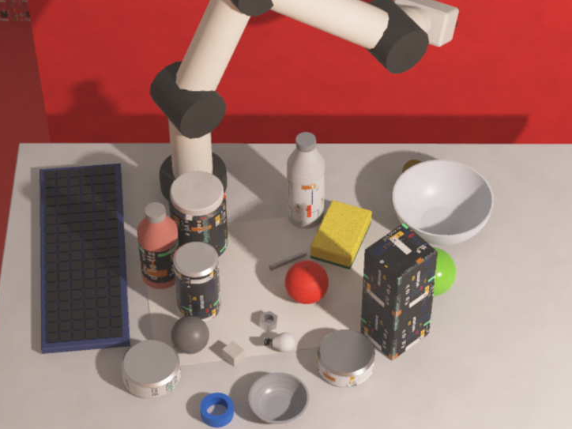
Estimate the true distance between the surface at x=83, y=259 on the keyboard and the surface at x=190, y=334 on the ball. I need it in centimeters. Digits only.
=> 25
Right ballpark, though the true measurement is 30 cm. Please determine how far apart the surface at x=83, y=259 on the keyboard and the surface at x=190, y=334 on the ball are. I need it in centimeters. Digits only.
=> 30
